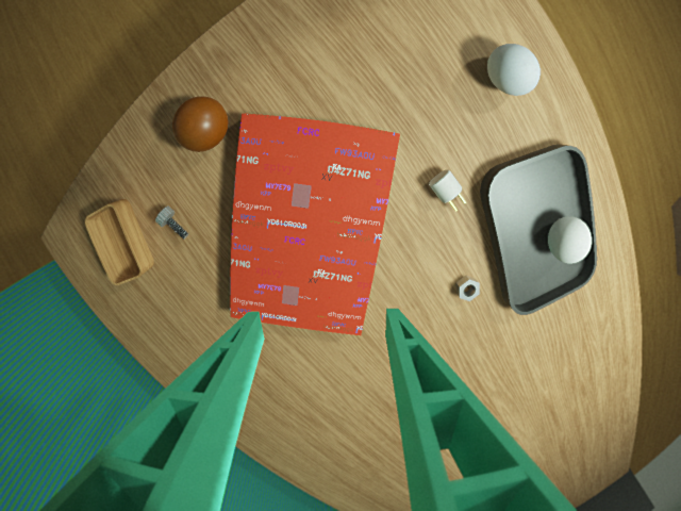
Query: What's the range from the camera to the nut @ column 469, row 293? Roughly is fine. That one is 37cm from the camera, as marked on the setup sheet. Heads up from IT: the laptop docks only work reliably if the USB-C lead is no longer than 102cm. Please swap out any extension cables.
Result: The answer is 37cm.
